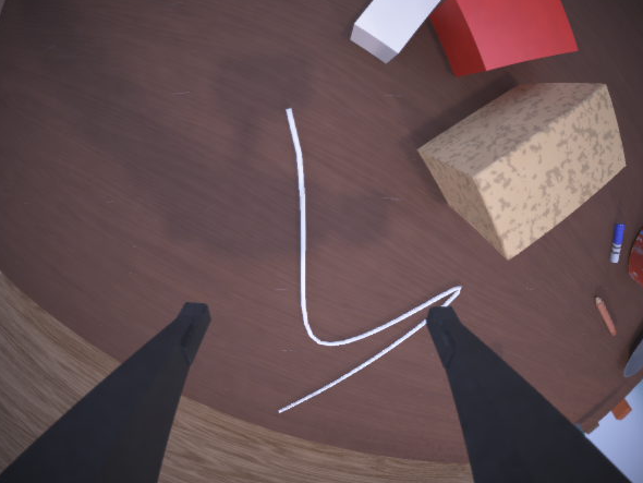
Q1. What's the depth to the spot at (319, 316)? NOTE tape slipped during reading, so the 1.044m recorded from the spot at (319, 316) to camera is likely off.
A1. 0.234m or so.

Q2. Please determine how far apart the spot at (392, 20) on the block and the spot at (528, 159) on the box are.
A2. Just about 0.093m.

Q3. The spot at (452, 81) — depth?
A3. About 0.155m.

